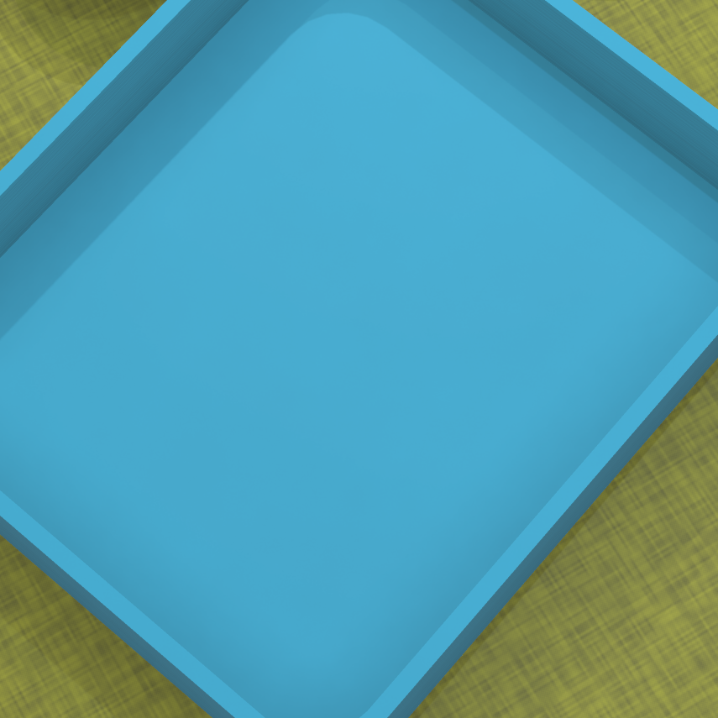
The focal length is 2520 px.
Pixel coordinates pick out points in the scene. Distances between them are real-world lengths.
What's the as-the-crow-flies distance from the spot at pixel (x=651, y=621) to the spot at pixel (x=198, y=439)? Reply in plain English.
As the crow flies, the spot at pixel (x=651, y=621) to the spot at pixel (x=198, y=439) is 19.7 centimetres.

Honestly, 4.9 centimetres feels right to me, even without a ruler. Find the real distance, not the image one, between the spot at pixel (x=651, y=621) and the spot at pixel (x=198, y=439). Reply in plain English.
The spot at pixel (x=651, y=621) and the spot at pixel (x=198, y=439) are 19.7 centimetres apart.

